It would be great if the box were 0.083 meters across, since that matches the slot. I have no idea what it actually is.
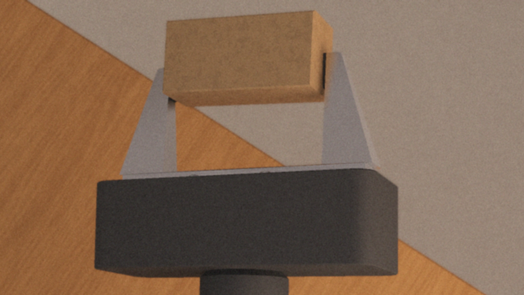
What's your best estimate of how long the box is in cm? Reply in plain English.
The overall length of the box works out to 7.4 cm.
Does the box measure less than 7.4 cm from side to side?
yes
